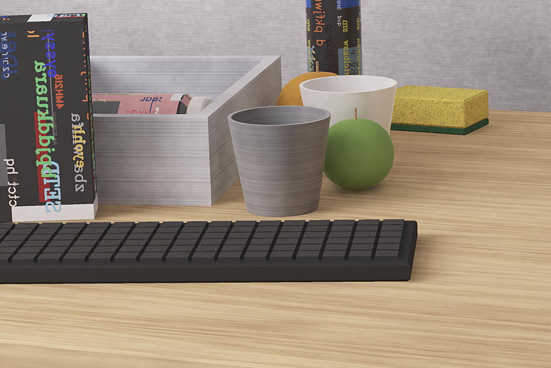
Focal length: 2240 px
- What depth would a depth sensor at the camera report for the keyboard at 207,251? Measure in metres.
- Somewhere near 1.64 meters.
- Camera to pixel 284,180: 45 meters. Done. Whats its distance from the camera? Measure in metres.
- That 45 meters doesn't fit this picture. I'd estimate 1.79 meters.
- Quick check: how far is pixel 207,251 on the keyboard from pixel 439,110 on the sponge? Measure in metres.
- Looks like 0.52 meters.
